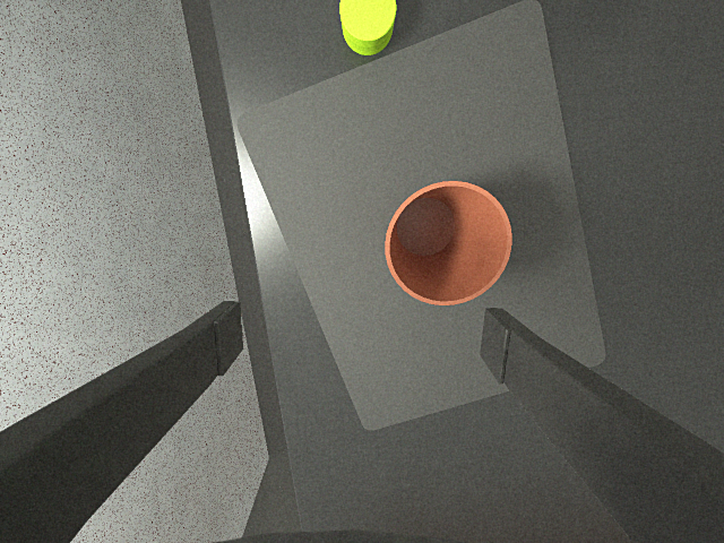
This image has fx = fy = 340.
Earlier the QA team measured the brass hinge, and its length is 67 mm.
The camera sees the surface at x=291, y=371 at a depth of 360 mm.
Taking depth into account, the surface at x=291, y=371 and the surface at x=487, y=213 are 249 mm apart.
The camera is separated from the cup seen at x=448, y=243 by 314 mm.
